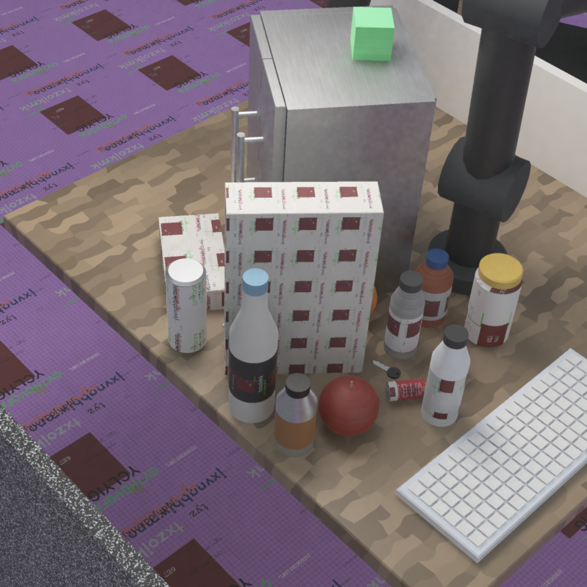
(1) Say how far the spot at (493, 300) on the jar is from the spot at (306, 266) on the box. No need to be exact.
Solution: Approximately 28 cm
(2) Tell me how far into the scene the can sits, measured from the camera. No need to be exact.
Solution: Approximately 144 cm
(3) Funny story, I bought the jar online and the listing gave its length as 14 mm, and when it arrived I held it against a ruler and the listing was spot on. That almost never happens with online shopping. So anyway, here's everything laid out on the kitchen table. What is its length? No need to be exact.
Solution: That 14 mm doesn't fit this picture. I'd estimate 14 cm.
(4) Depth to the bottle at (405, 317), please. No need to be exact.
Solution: Approximately 146 cm
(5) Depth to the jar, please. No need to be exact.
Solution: Approximately 147 cm
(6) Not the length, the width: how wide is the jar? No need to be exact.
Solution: Approximately 6 cm
